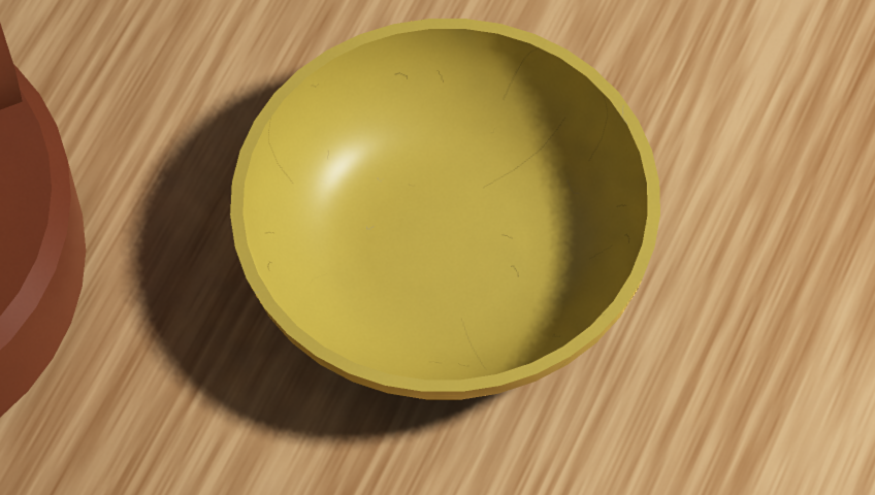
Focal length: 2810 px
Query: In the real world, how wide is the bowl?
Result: 101mm
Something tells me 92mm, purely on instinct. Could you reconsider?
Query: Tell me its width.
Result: 101mm
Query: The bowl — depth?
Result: 695mm
